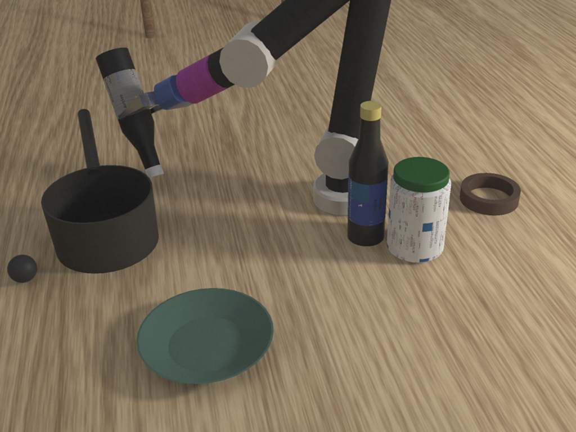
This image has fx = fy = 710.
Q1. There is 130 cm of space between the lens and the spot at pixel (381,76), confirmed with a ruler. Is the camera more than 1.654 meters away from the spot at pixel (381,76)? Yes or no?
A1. No.

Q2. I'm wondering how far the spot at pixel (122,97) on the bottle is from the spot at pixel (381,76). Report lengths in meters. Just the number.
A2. 0.524

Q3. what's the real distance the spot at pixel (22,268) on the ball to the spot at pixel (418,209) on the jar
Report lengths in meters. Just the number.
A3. 0.456

